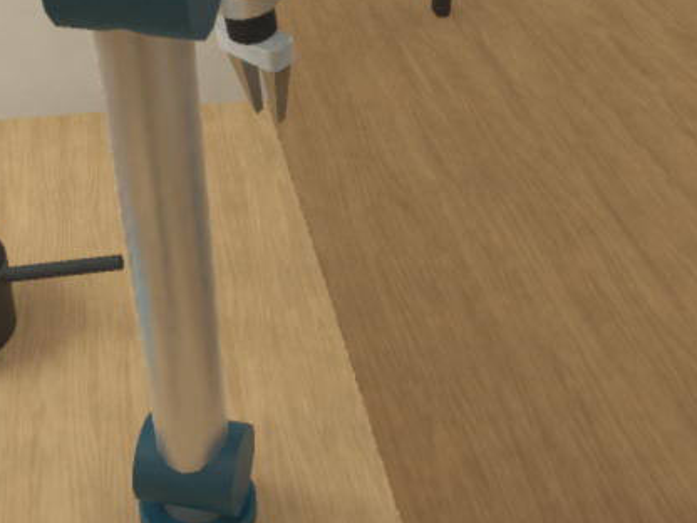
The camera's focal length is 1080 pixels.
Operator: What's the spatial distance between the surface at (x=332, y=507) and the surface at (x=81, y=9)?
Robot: 28.8 in.
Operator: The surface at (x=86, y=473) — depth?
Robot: 52.6 in.
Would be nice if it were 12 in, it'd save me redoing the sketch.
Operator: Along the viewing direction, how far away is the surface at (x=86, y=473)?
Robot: 52.6 in.
